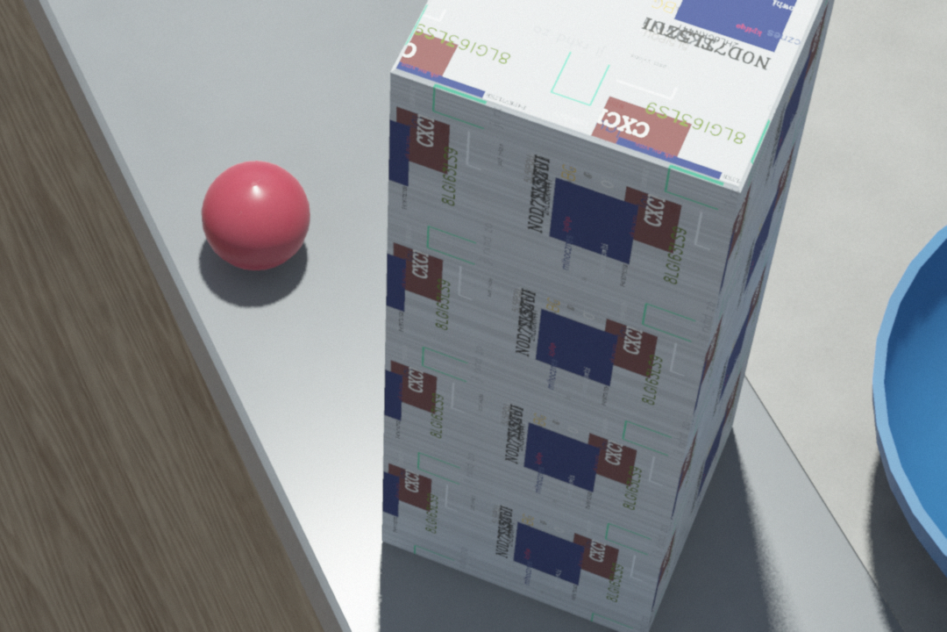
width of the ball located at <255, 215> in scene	30 mm
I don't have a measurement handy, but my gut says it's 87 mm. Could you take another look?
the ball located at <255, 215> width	30 mm
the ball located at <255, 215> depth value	752 mm
